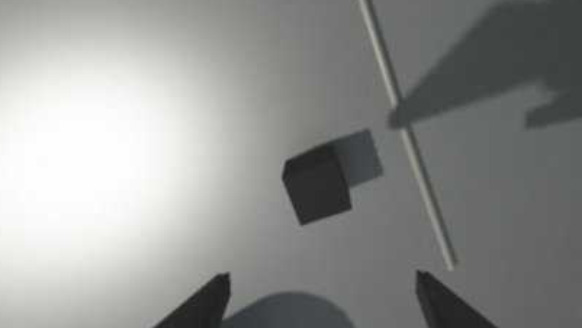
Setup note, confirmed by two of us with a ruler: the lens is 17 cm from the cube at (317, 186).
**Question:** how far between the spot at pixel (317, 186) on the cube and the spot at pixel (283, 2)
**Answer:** 7.3 cm

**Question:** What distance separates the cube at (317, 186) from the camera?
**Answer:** 17 cm

